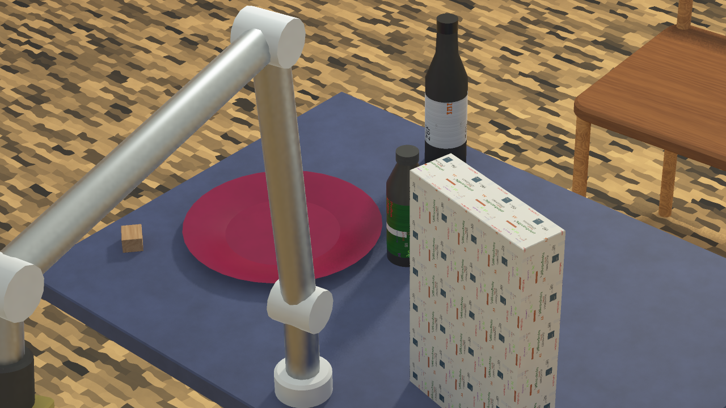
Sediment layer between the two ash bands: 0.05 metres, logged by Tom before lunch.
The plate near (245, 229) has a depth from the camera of 2.34 metres.
